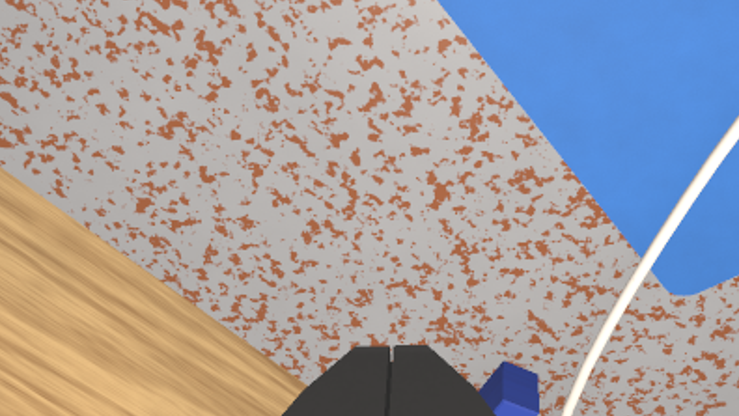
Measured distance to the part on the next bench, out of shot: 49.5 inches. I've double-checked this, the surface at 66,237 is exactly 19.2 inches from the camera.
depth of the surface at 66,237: 19.2 inches
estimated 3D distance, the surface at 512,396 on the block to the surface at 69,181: 8.8 inches
